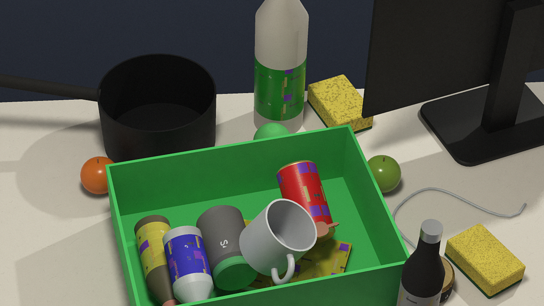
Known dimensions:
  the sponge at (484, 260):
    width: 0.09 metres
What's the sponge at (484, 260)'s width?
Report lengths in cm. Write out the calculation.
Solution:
Physical size ~ 9.0 cm (from the question)
There's nothing to calculate: the width is 9.0 cm.
